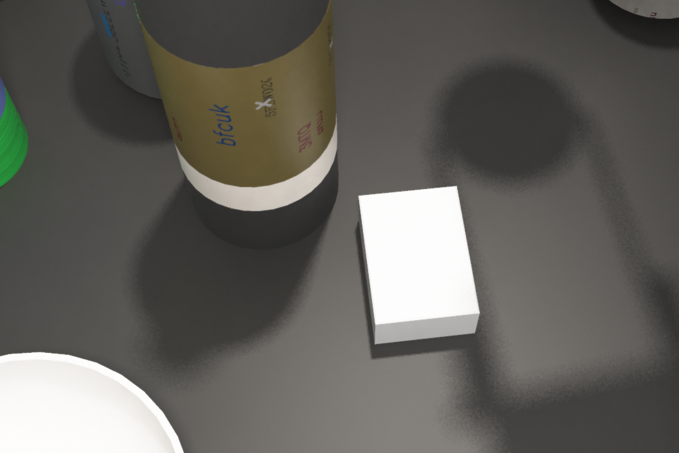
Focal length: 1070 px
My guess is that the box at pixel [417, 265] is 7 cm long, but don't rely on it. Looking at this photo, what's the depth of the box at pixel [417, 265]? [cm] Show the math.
Actual span ~ 7.1 cm
Endpoints: (409, 191), (428, 337)
Apparent span = sqrt((428 - 409)**2 + (337 - 191)**2) = 147 px
Depth = focal length * actual span / apparent span = 1070 * 7.1 / 147 = 51.7 cm
